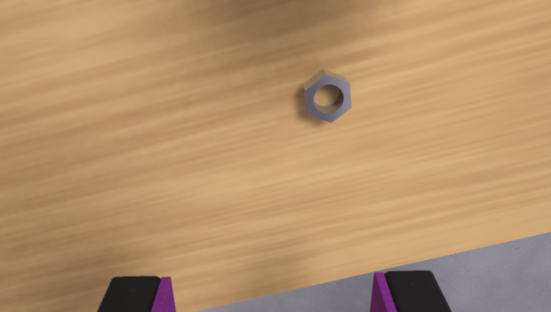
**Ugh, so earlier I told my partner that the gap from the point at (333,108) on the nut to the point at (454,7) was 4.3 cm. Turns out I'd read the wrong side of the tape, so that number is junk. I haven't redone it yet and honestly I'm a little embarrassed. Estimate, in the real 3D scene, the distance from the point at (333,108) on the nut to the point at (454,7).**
5.5 cm

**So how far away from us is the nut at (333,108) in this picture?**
16.2 cm

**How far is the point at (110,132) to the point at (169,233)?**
5.1 cm

